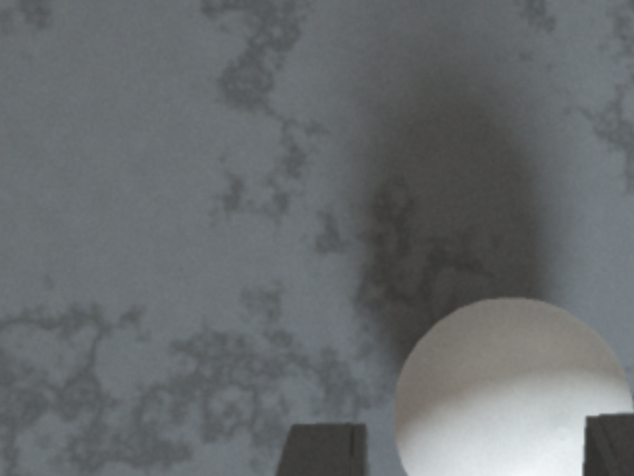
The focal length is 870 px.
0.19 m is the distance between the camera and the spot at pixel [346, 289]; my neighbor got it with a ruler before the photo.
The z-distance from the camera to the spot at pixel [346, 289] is 0.19 m.
